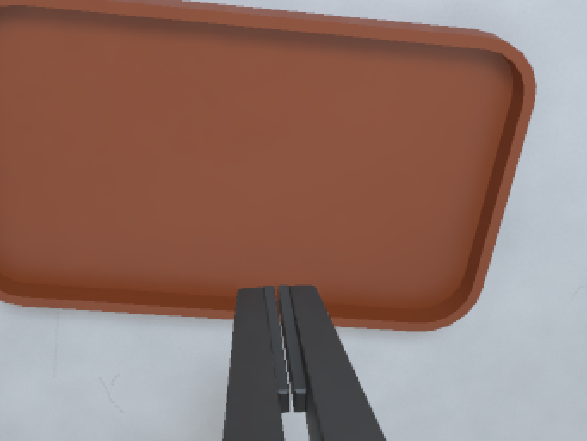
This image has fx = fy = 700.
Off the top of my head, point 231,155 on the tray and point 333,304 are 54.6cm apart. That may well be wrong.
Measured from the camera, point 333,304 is 27cm away.
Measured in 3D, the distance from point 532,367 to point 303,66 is 16.1cm.
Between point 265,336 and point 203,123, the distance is 11.5cm.
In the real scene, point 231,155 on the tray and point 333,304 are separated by 7.2cm, point to point.
